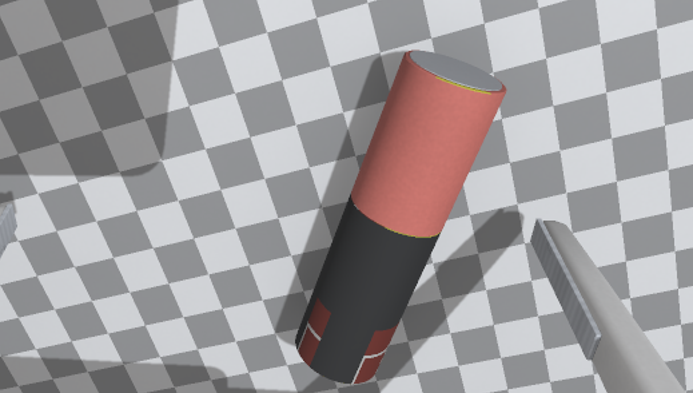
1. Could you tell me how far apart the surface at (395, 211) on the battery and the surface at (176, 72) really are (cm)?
around 4.9 centimeters
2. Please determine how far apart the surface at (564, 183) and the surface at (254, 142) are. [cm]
around 6.2 centimeters
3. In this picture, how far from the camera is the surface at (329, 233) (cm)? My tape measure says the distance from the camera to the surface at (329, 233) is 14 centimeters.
14 centimeters
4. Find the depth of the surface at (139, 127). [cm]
around 12.8 centimeters
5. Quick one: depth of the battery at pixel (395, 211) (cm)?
around 11.8 centimeters
